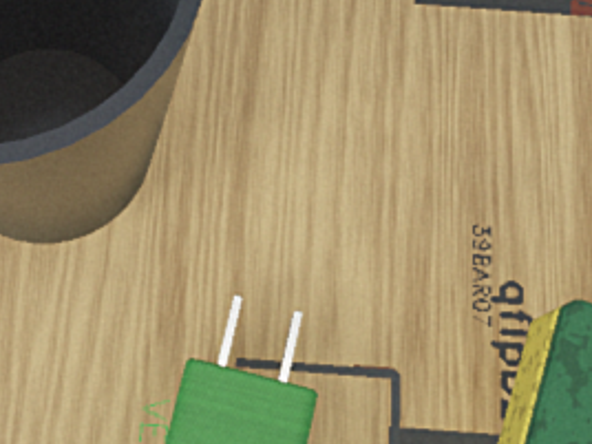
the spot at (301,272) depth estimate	250 mm
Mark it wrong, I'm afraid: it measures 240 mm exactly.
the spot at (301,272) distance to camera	240 mm
